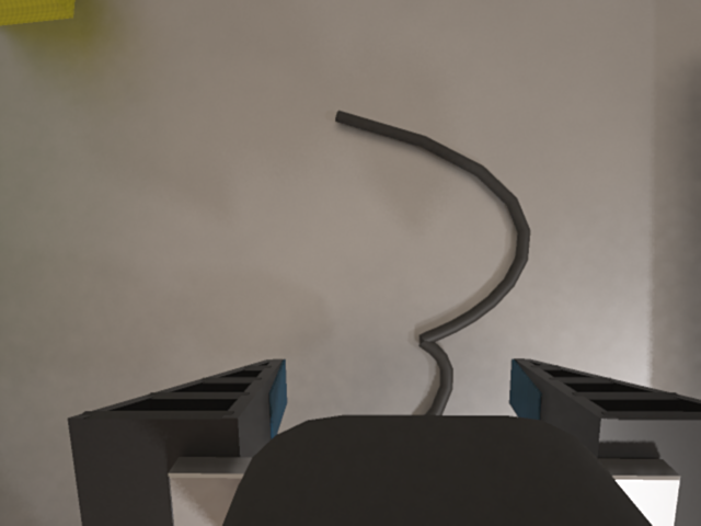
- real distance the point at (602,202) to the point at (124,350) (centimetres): 22.7
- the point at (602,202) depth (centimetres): 20.6
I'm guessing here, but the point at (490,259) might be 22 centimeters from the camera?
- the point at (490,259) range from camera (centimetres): 20.7
